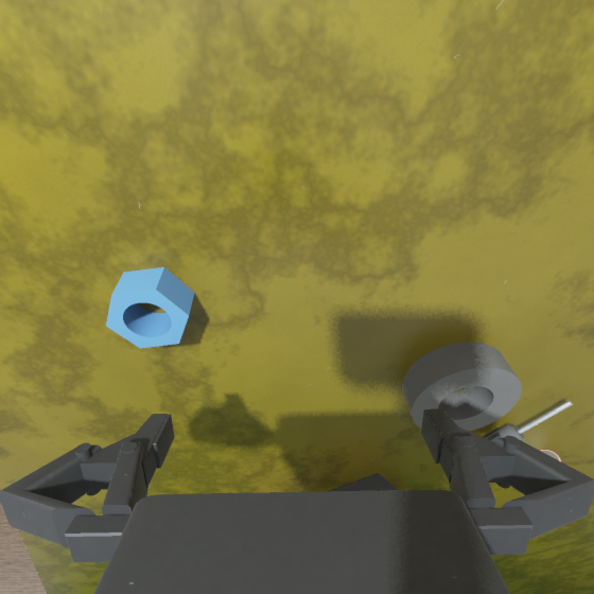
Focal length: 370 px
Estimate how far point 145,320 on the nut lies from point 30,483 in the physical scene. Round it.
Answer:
3 inches.
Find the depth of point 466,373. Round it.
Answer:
8 inches.
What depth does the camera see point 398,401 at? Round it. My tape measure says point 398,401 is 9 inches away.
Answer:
9 inches.
